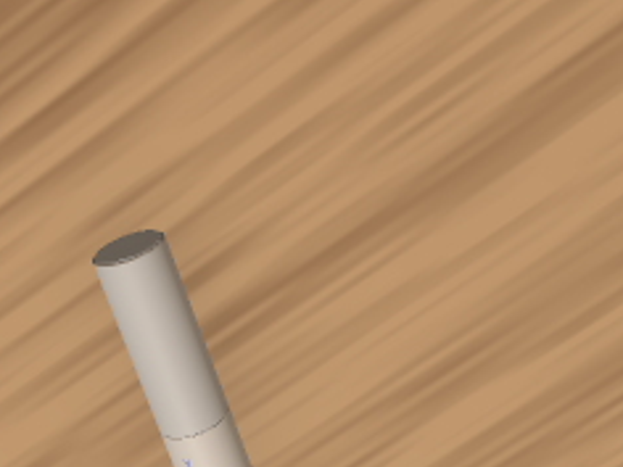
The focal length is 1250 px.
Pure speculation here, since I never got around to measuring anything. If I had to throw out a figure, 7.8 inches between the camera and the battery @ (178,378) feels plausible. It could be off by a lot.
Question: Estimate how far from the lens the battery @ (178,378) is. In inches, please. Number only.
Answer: 6.7

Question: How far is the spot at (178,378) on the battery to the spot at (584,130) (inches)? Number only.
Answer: 2.6

